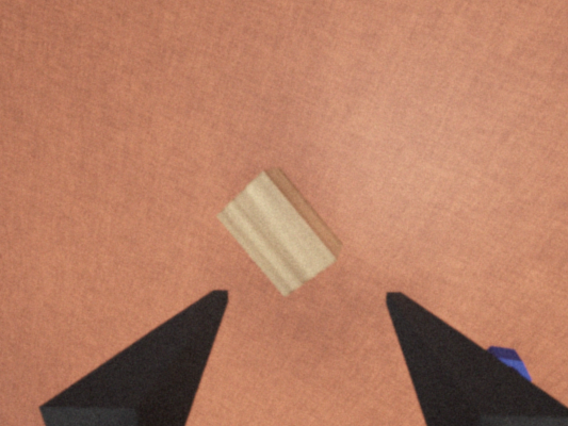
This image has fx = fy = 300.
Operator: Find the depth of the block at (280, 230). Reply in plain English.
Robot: The depth is 5.6 in.
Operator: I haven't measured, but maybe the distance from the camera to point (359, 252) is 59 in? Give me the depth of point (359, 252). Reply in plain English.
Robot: Approximately 6.3 in.
